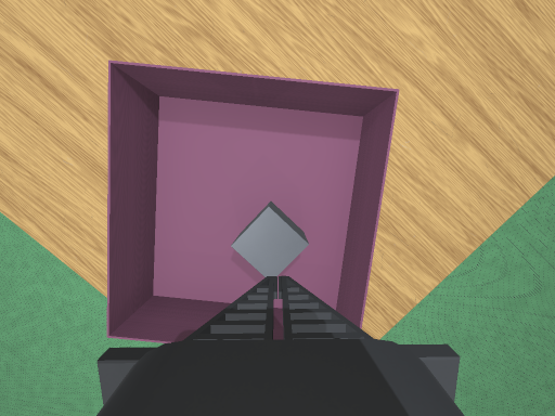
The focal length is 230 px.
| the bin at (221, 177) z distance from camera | 27.8 centimetres. |
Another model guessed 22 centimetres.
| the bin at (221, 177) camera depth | 27.8 centimetres. |
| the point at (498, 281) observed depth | 127.9 centimetres. |
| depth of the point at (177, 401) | 4.6 centimetres. |
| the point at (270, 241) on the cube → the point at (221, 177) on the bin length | 10.5 centimetres. |
